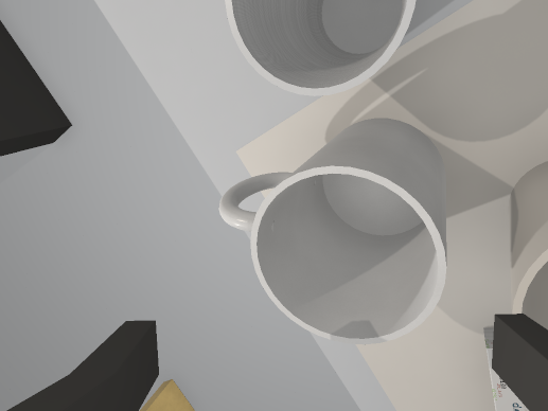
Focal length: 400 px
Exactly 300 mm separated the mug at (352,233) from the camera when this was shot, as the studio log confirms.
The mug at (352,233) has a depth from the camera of 300 mm.
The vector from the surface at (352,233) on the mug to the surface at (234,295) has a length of 1455 mm.
